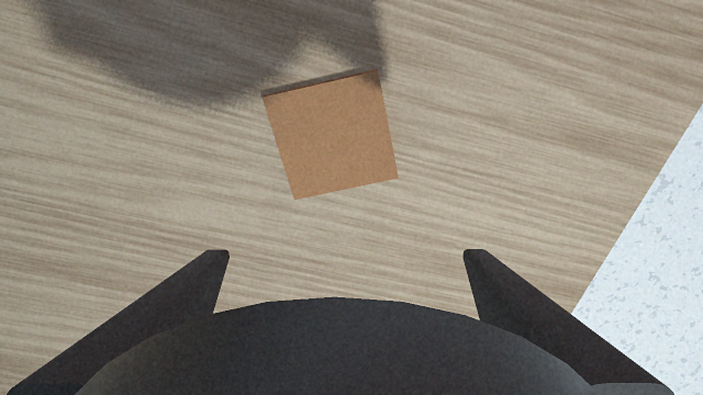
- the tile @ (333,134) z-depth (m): 0.18
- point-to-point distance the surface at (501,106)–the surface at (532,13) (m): 0.036
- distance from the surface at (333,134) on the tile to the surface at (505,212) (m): 0.088
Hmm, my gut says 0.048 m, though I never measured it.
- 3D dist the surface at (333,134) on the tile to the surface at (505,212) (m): 0.088
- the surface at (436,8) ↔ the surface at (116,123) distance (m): 0.134
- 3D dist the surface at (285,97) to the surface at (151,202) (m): 0.079
